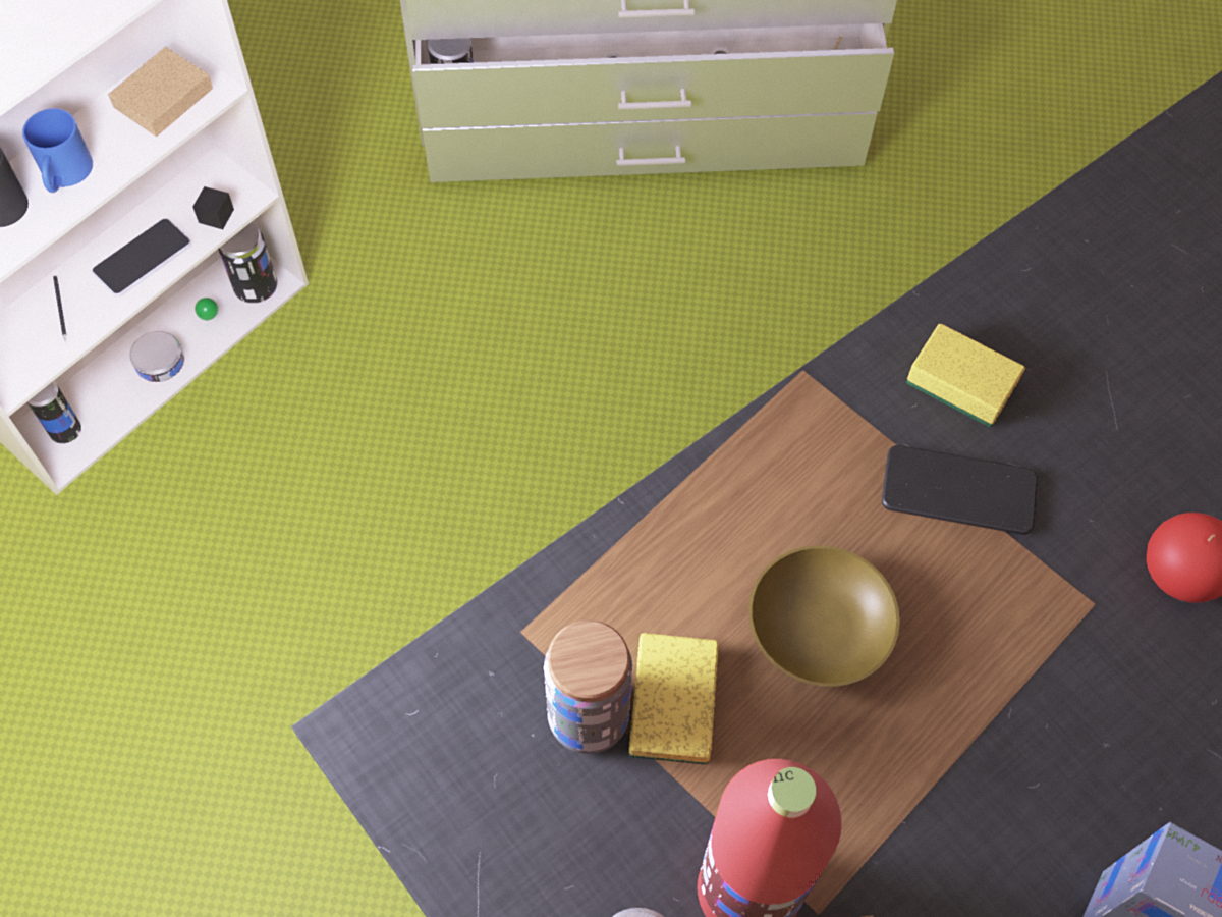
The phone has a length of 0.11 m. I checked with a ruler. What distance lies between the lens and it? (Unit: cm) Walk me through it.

Physical size = 11.0 cm (as stated)
Edges: (885, 476), (1035, 503)
Size in pixels = sqrt((1035 - 885)^2 + (503 - 476)^2) = 152 px
Focal length: about 1510 px
Depth = focal length * physical size / size in pixels = 1510 * 11.0 / 152 = 109.3 cm
